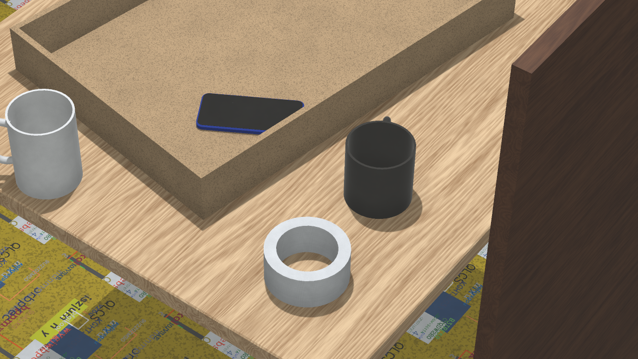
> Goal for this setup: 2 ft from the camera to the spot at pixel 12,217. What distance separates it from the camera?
10.7 ft from the camera.
